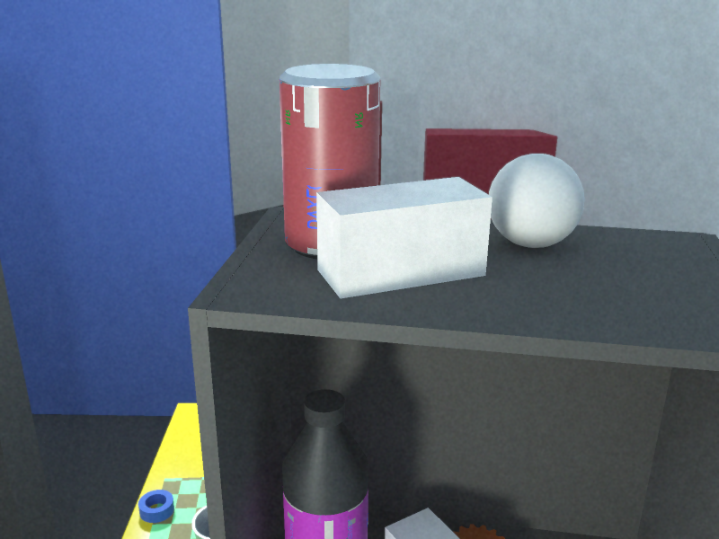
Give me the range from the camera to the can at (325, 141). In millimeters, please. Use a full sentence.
The camera depth at the can at (325, 141) is 476 mm.
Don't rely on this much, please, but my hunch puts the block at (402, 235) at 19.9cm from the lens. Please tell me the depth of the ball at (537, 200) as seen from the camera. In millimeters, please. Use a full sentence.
The ball at (537, 200) is at a depth of 496 mm.
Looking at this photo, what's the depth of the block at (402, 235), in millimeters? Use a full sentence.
The range from the camera to the block at (402, 235) is 458 mm.
